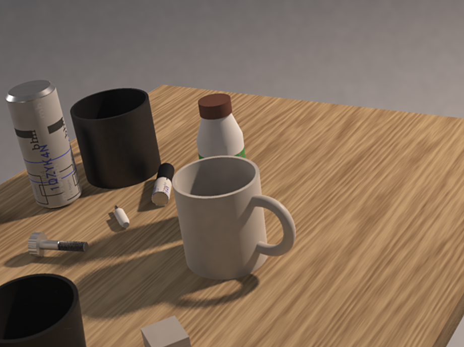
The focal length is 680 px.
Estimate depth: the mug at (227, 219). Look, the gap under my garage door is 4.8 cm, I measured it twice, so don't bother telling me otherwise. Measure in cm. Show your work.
Real size ≈ 9.0 cm
Edges: (180, 225), (283, 206)
Apparent size = √((283 − 180)² + (225 − 206)²) = 105 px
Distance = focal length × real size / apparent size = 680 × 9.0 / 105 = 58.3 cm
